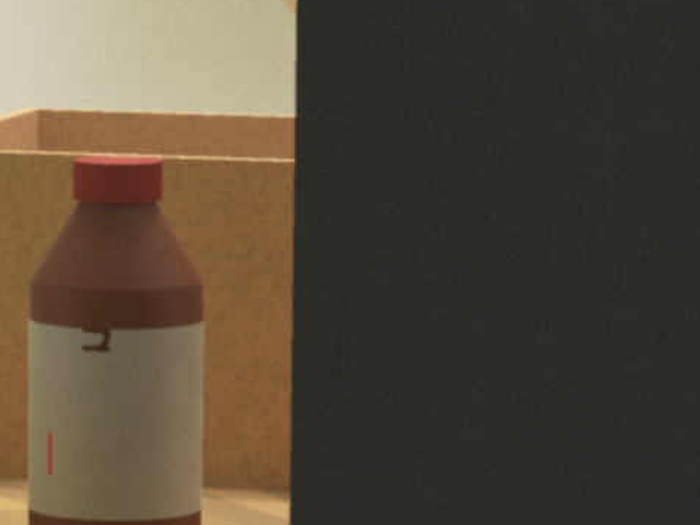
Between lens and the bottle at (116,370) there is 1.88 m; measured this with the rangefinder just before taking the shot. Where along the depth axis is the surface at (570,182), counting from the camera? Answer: The depth is 1.45 m.
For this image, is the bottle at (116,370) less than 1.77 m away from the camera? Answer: no
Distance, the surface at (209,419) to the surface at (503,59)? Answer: 0.66 m
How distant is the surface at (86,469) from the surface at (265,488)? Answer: Straight line: 0.2 m.
